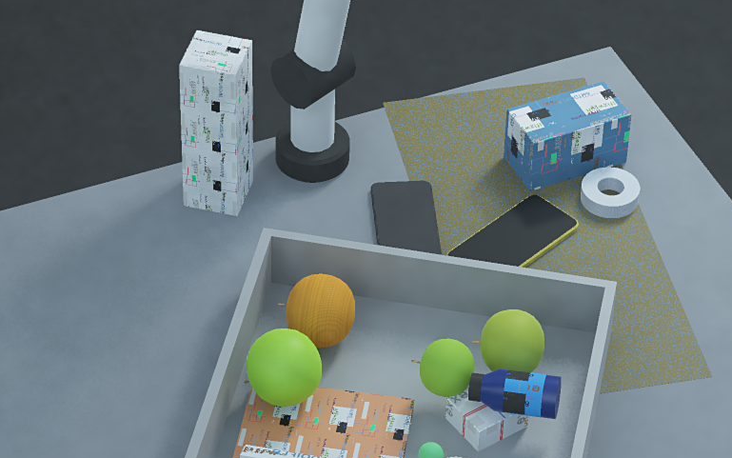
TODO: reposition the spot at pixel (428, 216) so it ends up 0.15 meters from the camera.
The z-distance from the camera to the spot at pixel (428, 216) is 3.29 meters.
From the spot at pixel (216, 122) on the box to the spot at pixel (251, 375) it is 0.34 meters.
